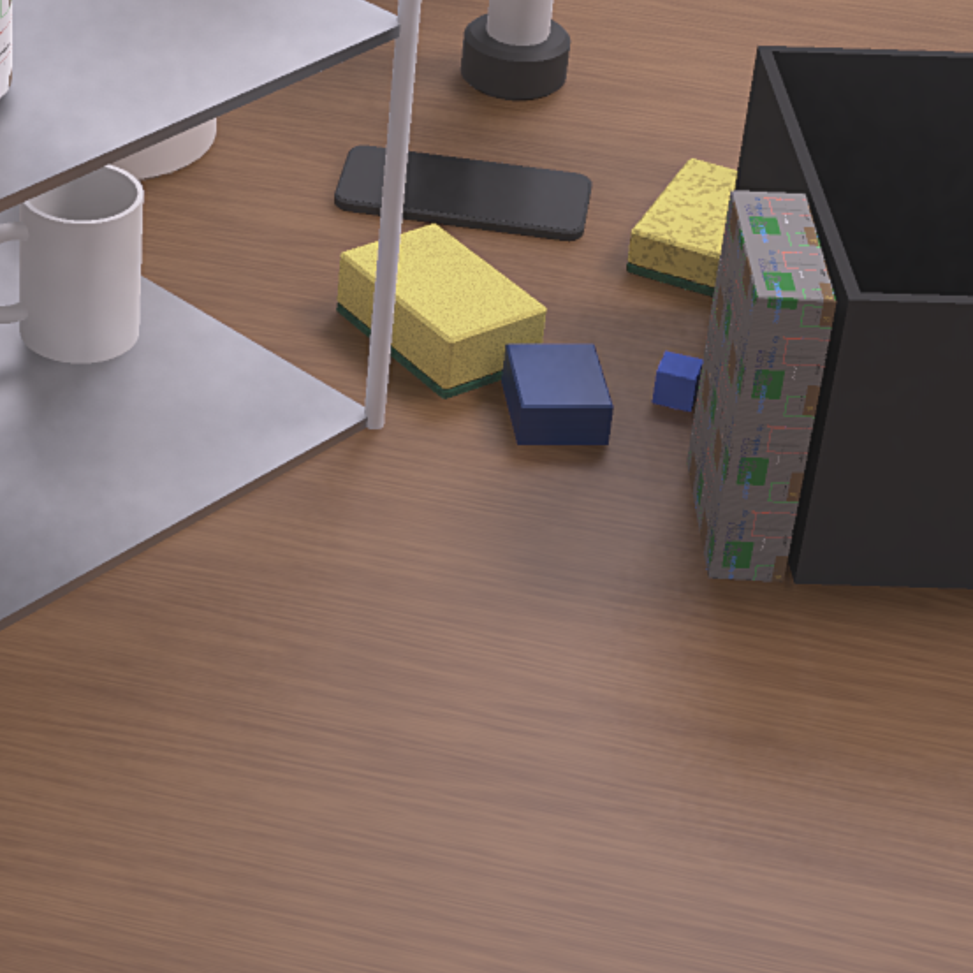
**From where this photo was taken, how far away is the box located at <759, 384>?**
1.35 m.

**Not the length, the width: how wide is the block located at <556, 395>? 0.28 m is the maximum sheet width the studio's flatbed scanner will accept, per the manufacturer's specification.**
0.06 m.

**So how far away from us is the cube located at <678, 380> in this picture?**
1.53 m.

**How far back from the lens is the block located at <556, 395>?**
1.5 m.

